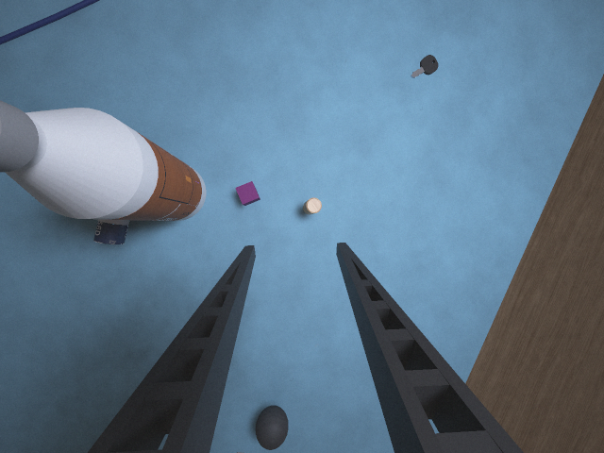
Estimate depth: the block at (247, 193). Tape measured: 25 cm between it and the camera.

25 cm

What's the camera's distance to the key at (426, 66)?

Roughly 29 cm

